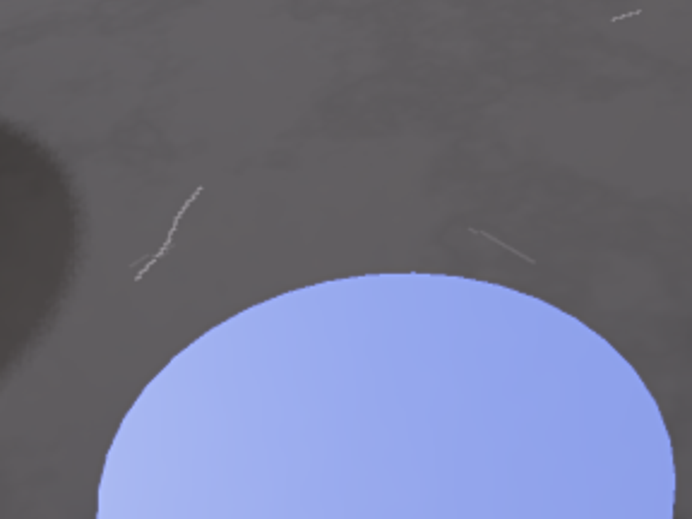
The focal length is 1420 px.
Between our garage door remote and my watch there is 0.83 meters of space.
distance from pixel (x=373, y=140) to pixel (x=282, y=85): 0.023 meters.
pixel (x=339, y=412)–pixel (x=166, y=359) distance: 0.048 meters.
